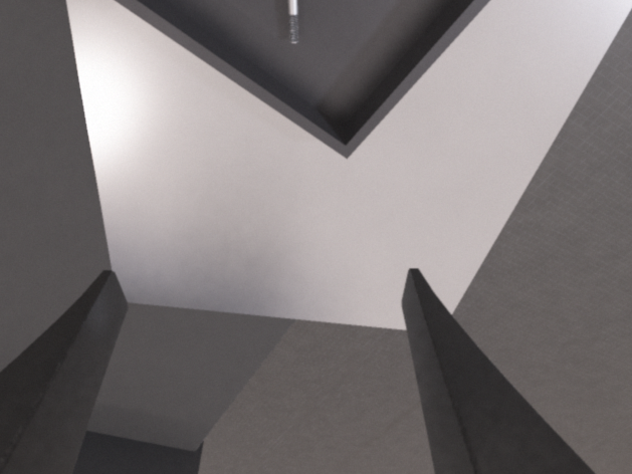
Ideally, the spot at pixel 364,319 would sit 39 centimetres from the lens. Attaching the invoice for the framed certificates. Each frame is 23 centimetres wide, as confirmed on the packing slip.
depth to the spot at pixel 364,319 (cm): 47
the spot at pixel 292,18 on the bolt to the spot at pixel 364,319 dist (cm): 31
